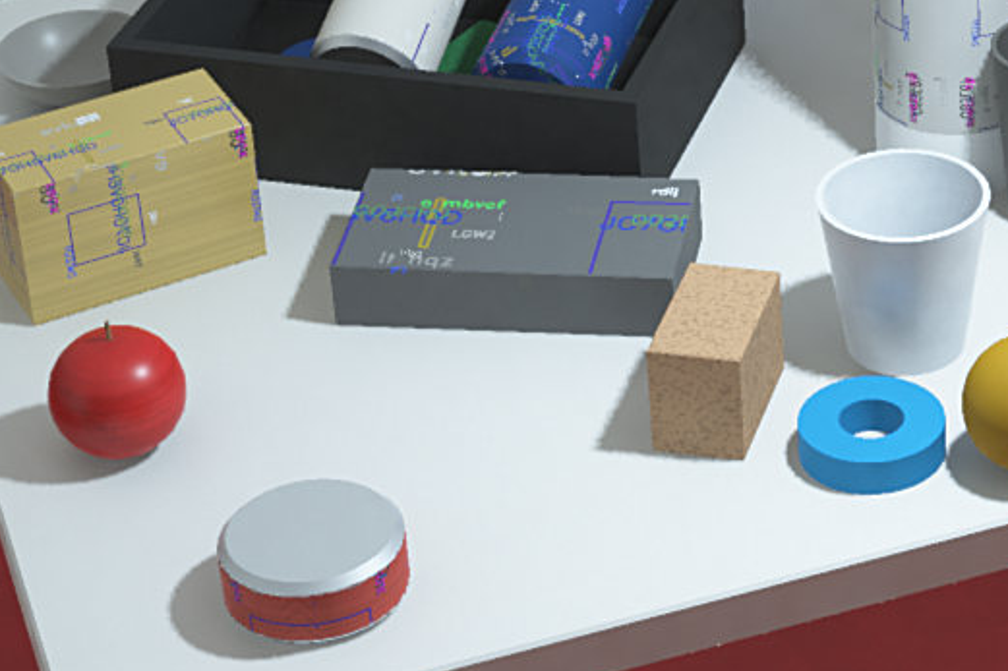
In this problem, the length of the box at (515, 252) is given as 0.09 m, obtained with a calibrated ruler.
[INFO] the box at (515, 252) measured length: 0.09 m
